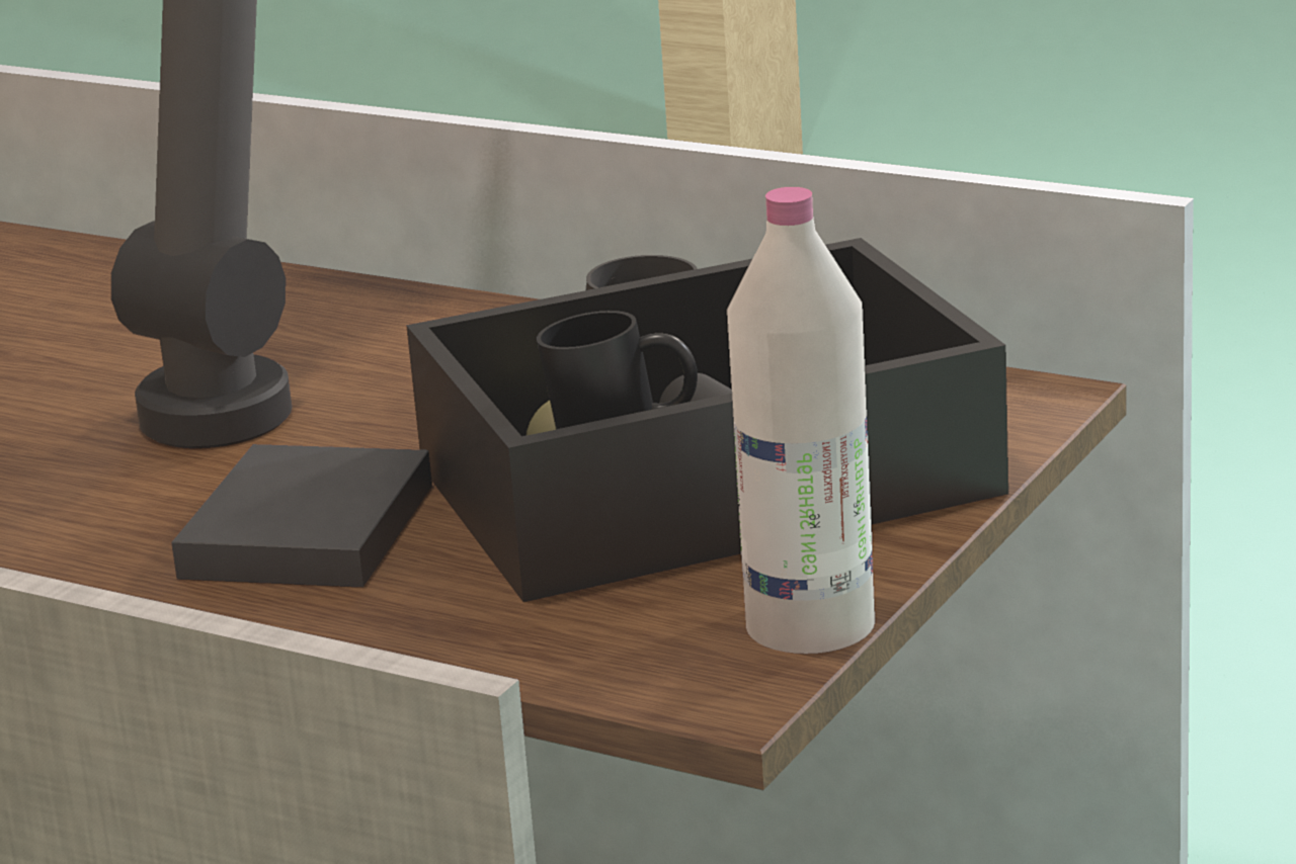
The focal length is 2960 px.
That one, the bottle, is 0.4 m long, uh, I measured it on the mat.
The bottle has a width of 0.1 m.
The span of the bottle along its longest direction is 0.4 m.
